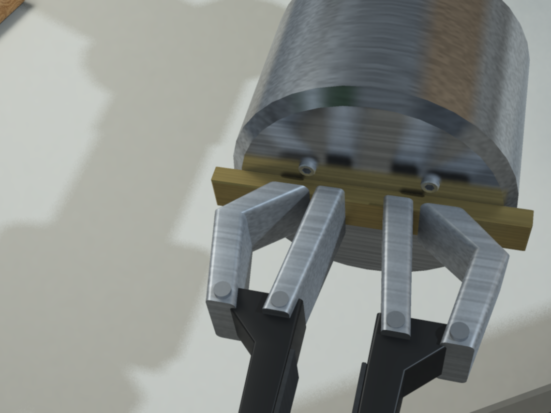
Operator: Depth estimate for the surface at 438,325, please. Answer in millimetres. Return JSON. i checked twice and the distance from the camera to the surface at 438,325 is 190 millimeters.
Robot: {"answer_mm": 190}
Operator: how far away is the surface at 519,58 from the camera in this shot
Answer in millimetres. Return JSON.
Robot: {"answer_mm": 228}
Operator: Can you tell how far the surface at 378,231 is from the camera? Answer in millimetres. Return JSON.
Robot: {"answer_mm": 237}
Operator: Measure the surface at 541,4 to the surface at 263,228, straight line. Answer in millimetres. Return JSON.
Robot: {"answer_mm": 331}
